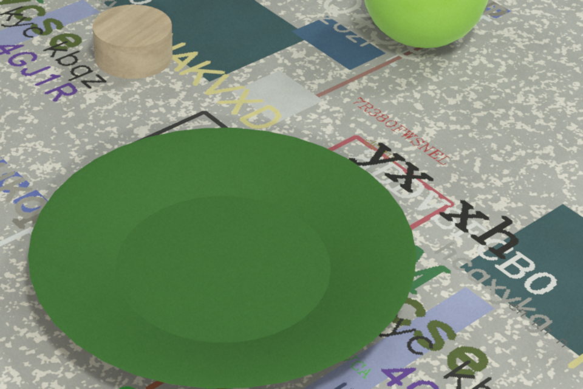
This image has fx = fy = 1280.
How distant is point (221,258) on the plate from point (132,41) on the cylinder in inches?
6.3 in

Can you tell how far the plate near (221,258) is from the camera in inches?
22.7 in

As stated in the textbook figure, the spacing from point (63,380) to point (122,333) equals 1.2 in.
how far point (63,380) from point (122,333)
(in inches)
1.2 in

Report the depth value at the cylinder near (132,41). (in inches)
26.8 in

